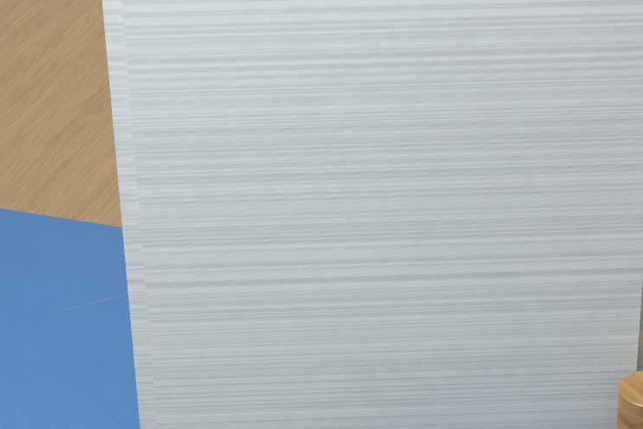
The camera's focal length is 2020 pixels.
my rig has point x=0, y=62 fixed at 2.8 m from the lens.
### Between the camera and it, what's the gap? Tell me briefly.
The camera is 2.8 m from point x=0, y=62.

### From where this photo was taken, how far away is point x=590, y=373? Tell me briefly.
0.946 m.

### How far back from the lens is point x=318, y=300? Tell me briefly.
0.922 m from the camera.

